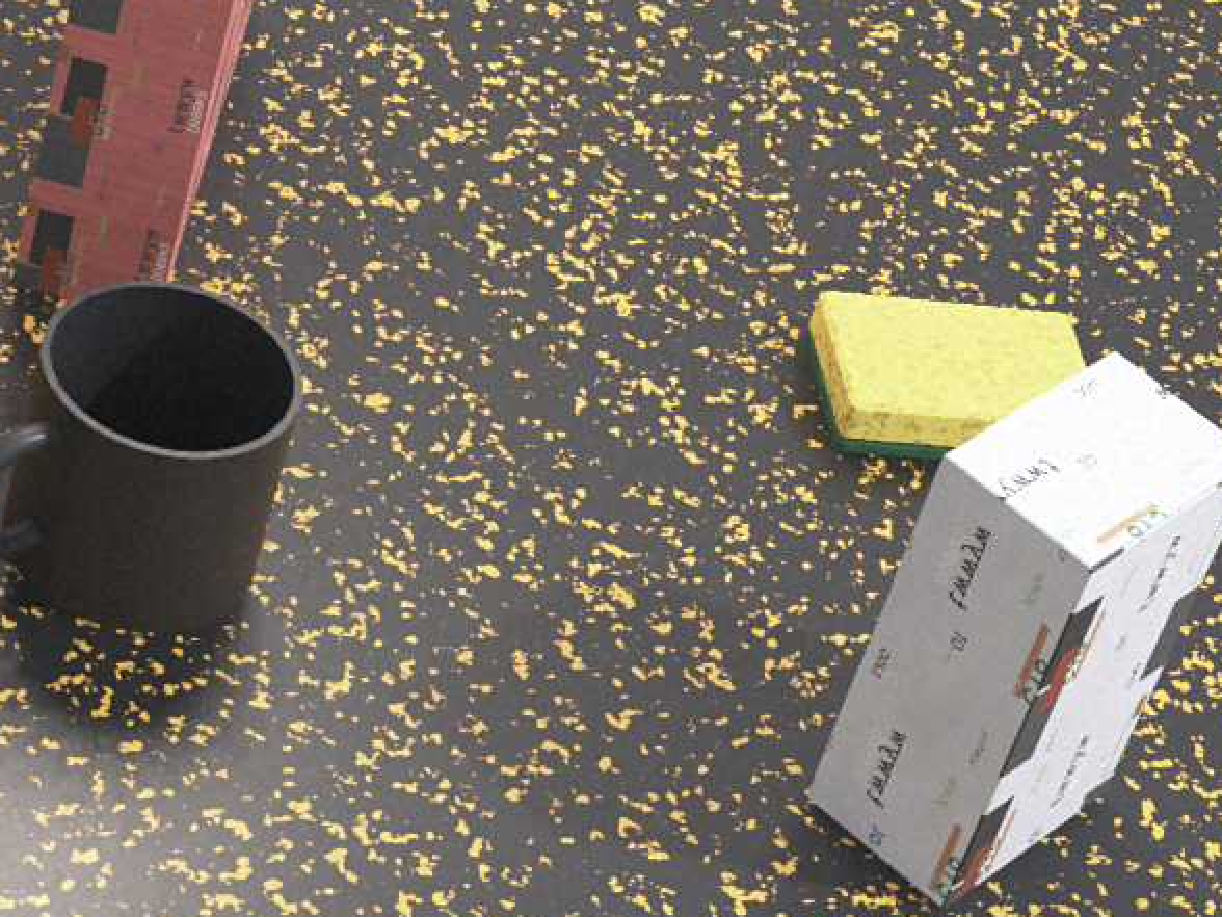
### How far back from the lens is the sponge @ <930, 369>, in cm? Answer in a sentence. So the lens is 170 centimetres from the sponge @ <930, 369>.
It's 170 centimetres away.

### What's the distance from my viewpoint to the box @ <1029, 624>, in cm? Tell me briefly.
Depth: 145 centimetres.

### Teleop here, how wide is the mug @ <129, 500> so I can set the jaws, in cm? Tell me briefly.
9 centimetres wide.

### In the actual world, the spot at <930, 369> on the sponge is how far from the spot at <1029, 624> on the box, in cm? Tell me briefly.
27 centimetres

